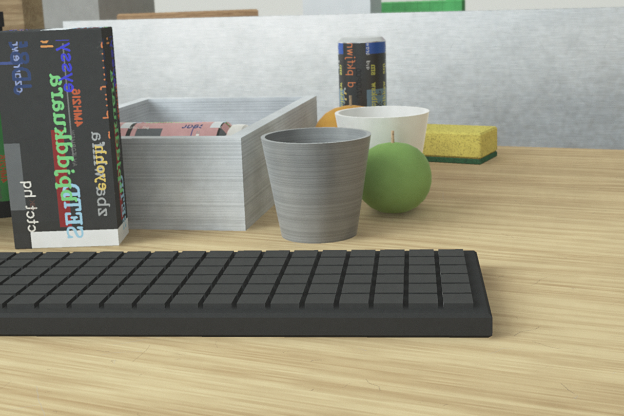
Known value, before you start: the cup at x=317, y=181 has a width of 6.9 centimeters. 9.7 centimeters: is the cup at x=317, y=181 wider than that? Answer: No
